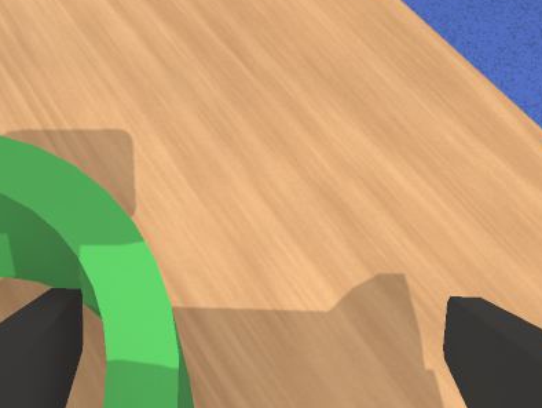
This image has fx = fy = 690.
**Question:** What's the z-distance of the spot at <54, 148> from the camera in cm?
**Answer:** 18.6 cm.

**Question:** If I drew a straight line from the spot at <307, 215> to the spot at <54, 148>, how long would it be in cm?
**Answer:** 7.2 cm.

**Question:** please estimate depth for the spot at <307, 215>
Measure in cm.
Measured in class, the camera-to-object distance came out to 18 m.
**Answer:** That 18 m doesn't fit this picture. I'd estimate 18 cm.

